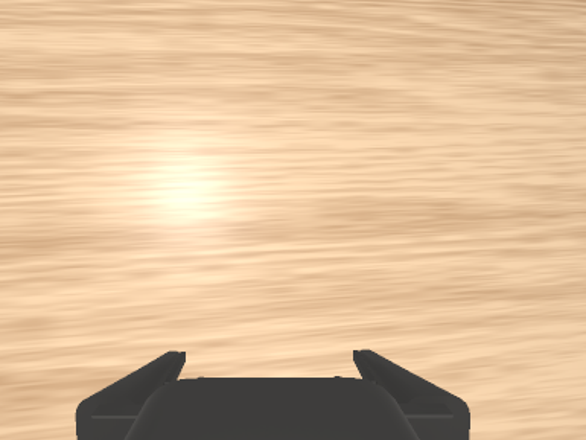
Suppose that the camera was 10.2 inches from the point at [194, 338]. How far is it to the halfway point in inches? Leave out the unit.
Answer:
5.1
